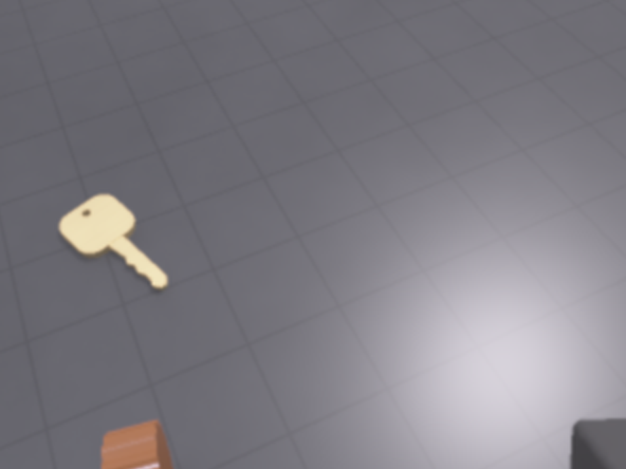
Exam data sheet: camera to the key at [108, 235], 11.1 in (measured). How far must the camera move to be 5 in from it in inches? 6.1 in
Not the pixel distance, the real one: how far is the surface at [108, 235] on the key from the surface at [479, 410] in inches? 6.1 in
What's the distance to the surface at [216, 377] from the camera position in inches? 9.7 in
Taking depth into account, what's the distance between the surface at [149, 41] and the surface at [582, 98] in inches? 8.6 in
